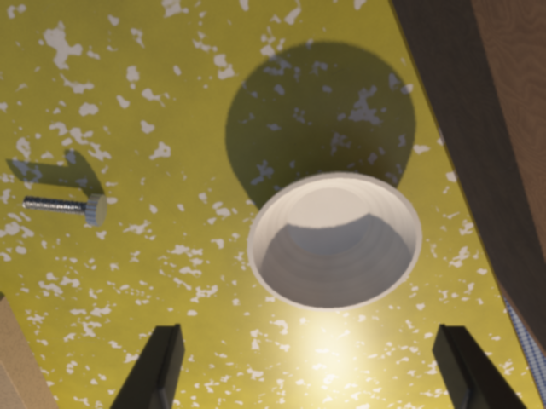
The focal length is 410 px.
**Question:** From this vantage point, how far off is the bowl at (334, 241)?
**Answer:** 261 mm

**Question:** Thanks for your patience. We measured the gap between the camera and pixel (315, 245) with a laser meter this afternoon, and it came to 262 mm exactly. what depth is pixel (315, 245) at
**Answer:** 262 mm

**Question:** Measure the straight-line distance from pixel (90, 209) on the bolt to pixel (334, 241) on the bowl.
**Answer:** 148 mm

